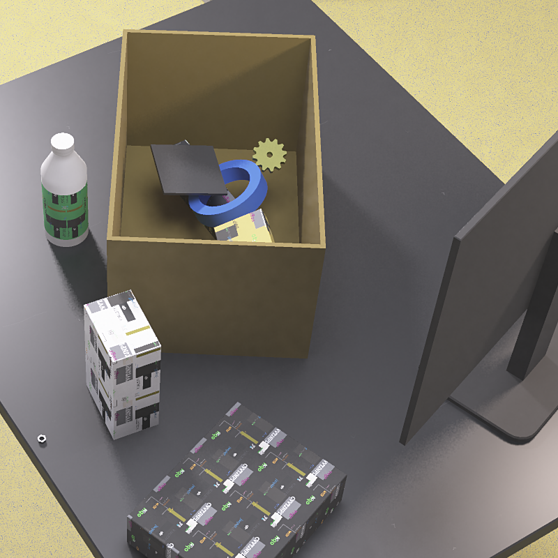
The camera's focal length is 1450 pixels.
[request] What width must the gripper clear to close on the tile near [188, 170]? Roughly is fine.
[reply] 0.1 m
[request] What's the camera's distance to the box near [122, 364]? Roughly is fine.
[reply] 1.7 m
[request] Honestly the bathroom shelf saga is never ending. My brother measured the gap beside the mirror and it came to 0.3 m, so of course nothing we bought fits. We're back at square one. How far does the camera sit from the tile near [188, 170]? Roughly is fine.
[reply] 2 m
